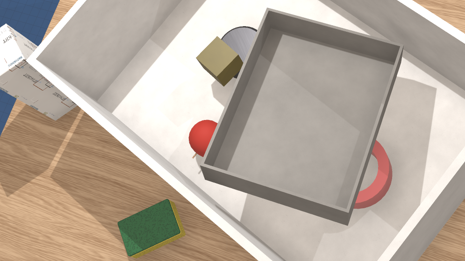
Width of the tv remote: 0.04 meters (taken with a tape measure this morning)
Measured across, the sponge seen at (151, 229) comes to 0.06 meters.
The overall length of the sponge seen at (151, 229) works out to 0.1 meters.
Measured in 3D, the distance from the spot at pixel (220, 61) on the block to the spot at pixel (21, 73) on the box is 0.3 meters.
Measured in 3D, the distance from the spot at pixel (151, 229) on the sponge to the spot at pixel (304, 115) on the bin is 0.3 meters.
